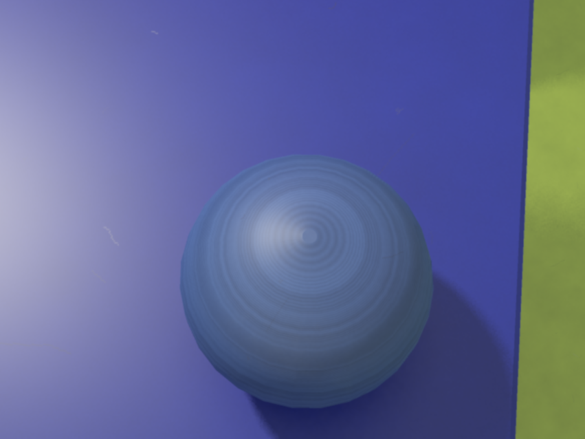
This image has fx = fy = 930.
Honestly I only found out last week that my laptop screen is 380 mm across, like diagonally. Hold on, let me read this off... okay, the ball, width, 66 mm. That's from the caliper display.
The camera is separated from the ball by 223 mm.
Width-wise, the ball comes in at 66 mm.
